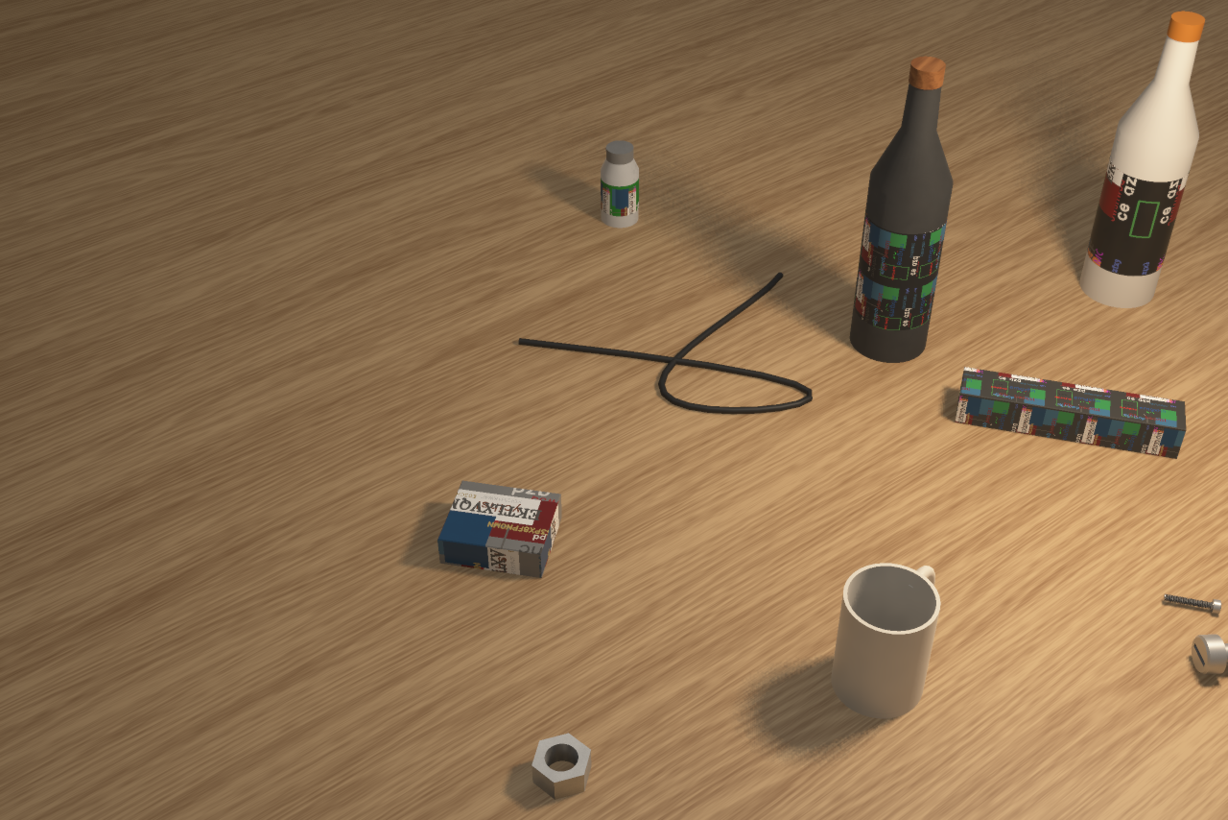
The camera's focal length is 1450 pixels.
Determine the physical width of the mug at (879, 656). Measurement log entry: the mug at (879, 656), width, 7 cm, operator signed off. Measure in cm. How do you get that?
Physical size = 7.0 cm, as given
No estimate is needed, so the answer is 7.0 cm.
